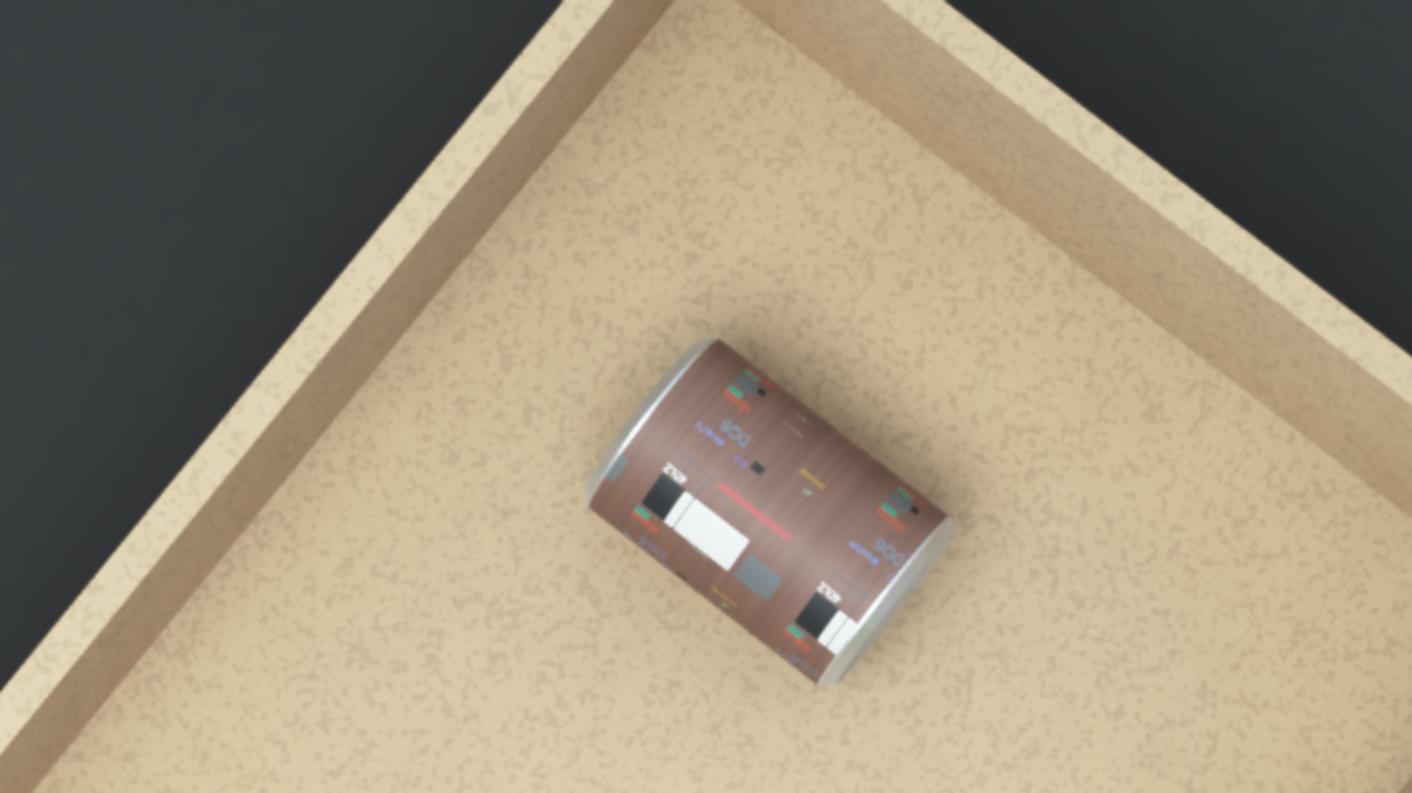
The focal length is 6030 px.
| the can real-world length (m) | 0.11 |
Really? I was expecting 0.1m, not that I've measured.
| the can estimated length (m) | 0.11 |
